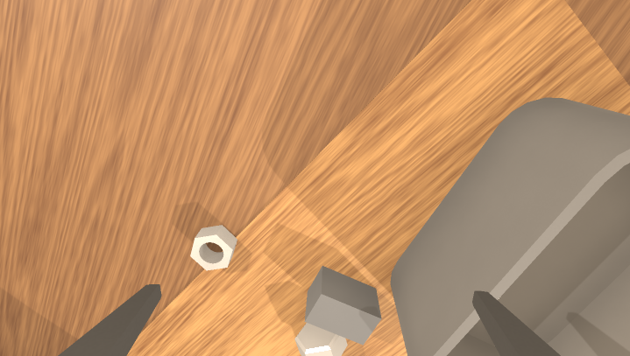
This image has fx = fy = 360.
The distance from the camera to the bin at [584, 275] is 249 millimetres.
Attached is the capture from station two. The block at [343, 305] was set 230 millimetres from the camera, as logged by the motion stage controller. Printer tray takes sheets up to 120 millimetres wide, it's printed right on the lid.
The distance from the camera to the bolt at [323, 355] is 245 millimetres.
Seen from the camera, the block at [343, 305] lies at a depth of 230 millimetres.
